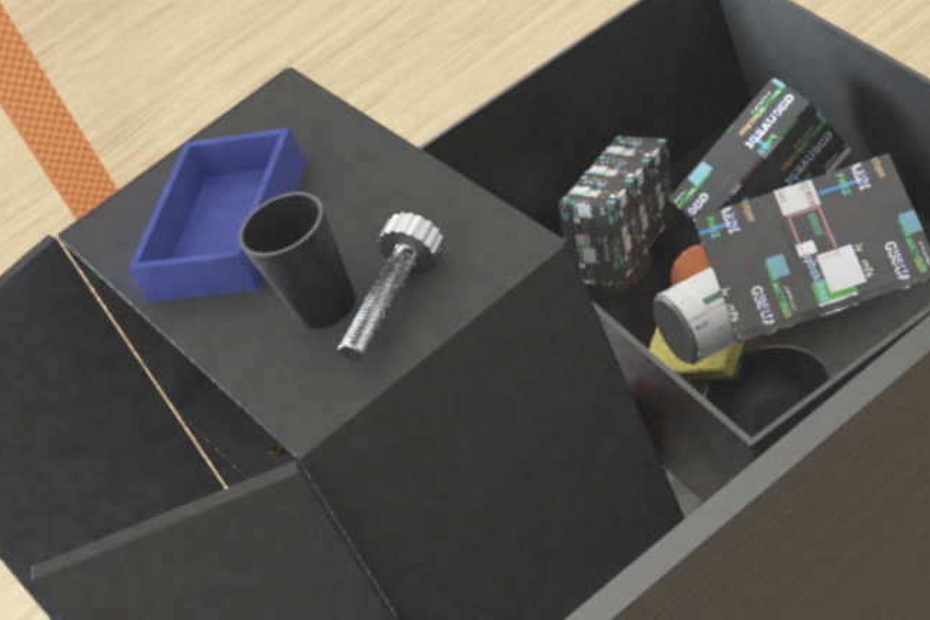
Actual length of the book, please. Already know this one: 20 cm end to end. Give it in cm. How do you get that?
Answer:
Physical span = 20.0 cm (given)
There's nothing to calculate: the length is 20.0 cm.
